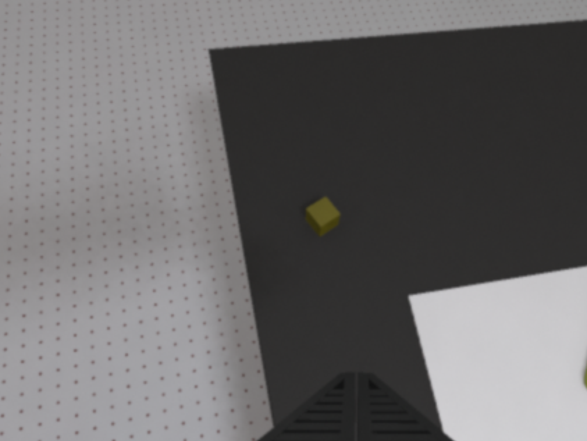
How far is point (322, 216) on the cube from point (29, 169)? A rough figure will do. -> 46 inches
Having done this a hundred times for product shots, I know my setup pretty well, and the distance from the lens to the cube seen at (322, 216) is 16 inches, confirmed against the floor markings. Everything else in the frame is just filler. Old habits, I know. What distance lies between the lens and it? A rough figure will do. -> 16 inches
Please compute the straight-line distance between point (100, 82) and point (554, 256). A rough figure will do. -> 57 inches
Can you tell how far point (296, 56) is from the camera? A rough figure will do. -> 21 inches
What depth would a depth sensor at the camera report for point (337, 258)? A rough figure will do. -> 16 inches
